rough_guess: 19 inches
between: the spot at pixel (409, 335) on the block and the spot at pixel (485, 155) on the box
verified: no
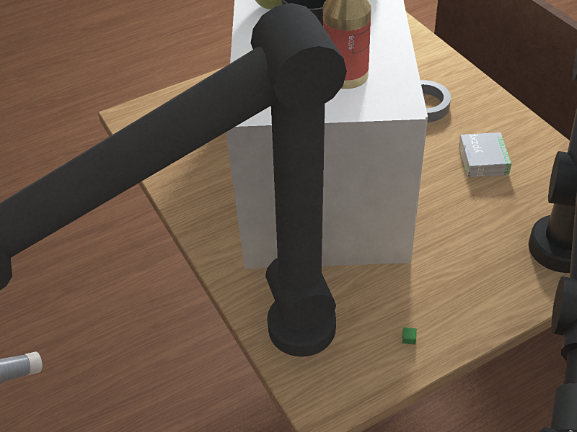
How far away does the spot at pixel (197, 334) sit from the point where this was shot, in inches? 77 inches
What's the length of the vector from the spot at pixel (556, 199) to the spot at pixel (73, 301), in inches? 53 inches
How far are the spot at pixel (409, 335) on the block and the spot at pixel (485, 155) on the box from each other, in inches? 16 inches
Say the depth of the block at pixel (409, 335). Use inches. 45 inches
